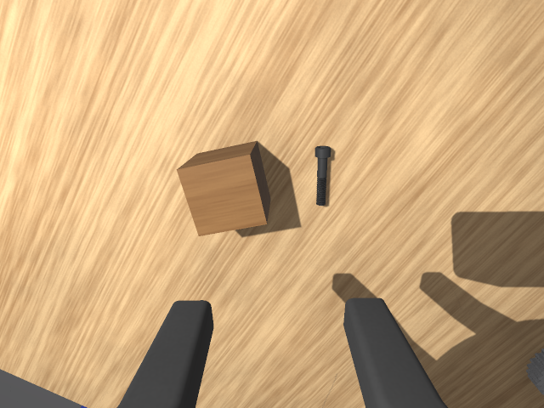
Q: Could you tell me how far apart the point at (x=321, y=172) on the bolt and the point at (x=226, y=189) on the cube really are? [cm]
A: I get 5 cm.
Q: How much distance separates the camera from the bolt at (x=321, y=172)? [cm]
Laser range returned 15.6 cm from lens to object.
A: I'll go with the given 15.6 cm.
